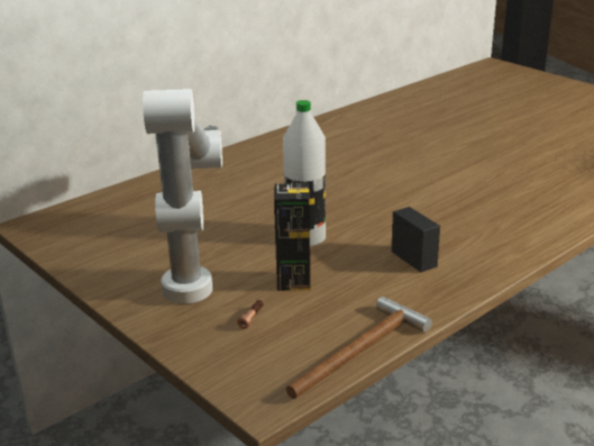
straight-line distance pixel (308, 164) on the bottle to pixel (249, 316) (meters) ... 0.36
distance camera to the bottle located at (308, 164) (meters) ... 1.73
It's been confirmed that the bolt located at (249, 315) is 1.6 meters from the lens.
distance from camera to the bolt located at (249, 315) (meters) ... 1.6
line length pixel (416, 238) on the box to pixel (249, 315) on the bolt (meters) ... 0.39
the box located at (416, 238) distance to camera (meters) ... 1.74
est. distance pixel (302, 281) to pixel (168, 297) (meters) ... 0.27
